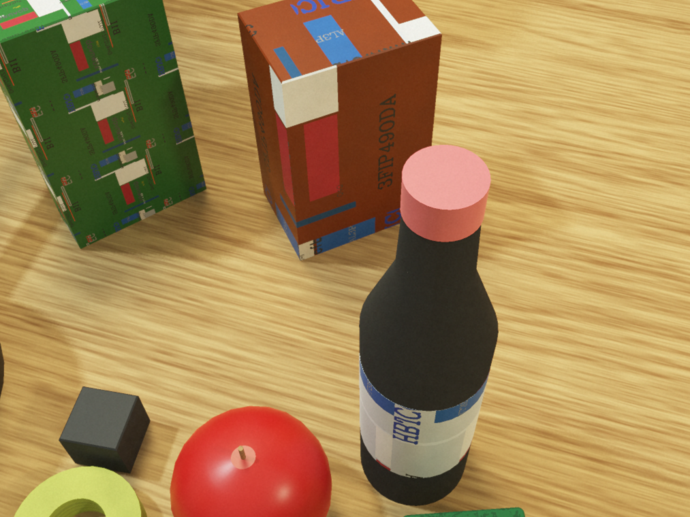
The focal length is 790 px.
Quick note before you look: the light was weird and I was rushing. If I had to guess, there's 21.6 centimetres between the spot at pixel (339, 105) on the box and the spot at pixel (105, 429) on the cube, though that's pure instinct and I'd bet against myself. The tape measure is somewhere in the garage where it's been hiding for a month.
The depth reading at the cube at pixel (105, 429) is 43 centimetres.
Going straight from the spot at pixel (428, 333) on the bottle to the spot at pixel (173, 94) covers 27.1 centimetres.
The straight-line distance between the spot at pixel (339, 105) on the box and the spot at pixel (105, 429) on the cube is 21.7 centimetres.
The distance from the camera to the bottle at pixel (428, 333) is 30.9 centimetres.
